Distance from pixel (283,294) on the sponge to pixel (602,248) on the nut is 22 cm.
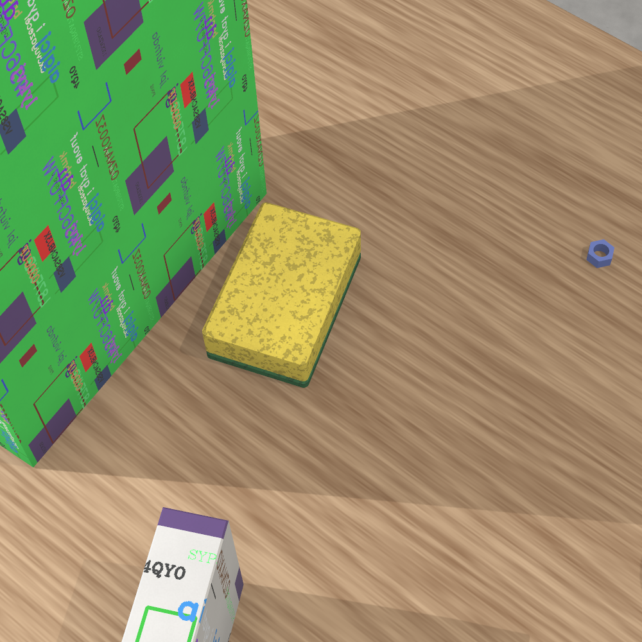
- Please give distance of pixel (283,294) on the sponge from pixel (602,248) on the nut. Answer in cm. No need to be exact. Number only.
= 22
